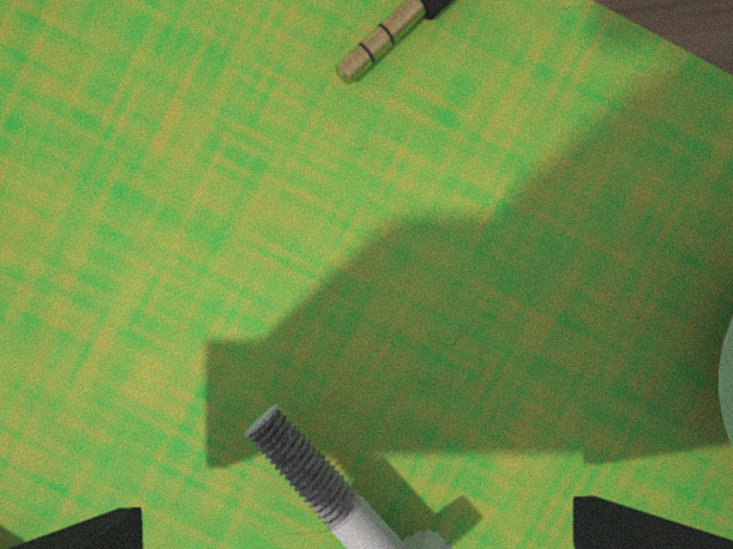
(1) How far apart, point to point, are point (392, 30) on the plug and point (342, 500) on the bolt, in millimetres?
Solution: 126
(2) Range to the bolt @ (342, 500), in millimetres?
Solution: 130
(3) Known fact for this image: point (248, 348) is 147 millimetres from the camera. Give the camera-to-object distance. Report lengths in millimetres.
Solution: 147
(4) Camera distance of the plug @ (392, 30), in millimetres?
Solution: 136
